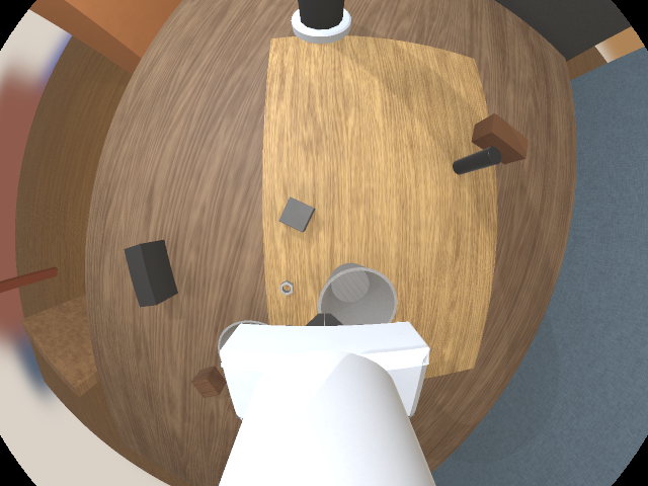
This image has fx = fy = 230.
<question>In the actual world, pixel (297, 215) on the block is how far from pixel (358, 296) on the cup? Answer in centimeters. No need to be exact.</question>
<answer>13</answer>
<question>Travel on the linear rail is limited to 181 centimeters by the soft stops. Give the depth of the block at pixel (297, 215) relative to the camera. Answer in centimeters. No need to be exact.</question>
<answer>26</answer>
